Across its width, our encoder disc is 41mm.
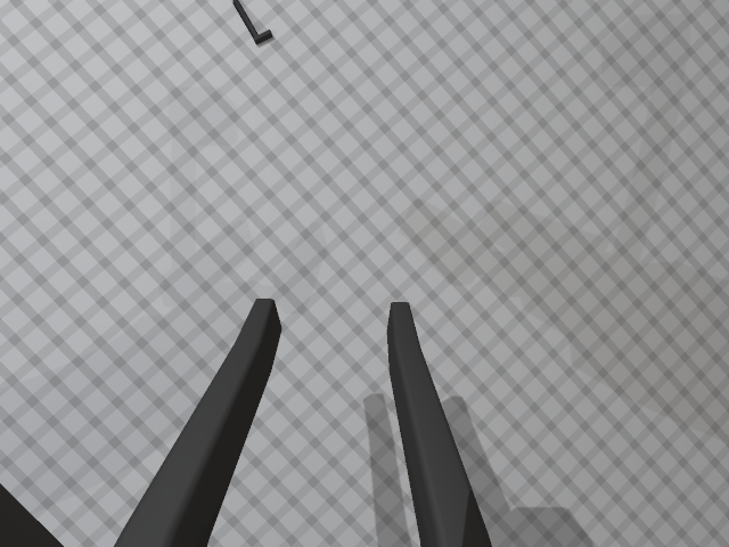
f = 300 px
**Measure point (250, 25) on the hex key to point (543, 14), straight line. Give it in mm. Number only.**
245

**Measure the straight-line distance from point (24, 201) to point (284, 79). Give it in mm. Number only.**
216

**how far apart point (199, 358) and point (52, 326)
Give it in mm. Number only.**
109

